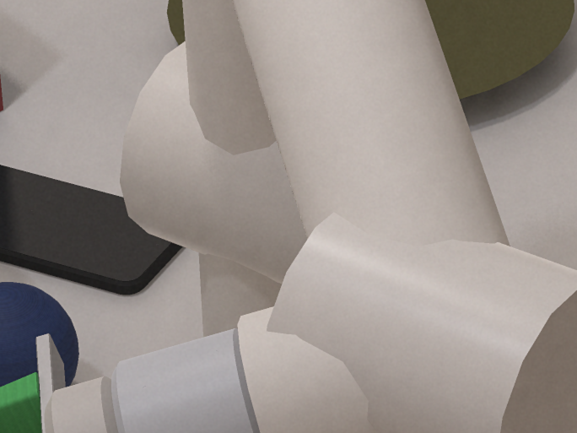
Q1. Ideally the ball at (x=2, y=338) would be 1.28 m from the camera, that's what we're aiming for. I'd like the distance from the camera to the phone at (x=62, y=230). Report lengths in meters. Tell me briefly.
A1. Estimated at 1.67 m.

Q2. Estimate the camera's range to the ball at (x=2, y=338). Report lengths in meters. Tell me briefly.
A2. About 1.51 m from the camera.

